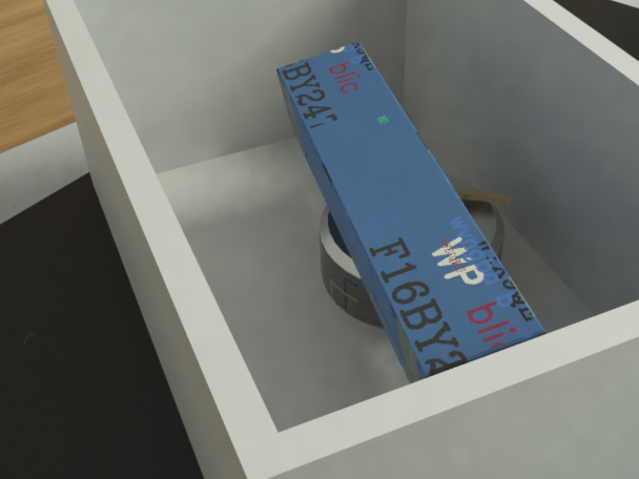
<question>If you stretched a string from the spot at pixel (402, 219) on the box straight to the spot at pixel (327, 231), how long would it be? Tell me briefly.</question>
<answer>approx 7.4 cm</answer>
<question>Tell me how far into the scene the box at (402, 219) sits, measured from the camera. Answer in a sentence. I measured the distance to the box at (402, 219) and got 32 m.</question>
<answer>About 32.3 cm, going by the photo. Is 32 m a typo?</answer>
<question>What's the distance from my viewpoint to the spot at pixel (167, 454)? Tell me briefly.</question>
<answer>Estimated at 34.8 cm.</answer>
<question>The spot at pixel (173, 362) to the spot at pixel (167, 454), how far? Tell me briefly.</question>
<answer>Around 5.8 cm, point to point.</answer>
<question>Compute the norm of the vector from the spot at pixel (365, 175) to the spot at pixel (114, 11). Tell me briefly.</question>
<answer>It's about 16.4 cm.</answer>
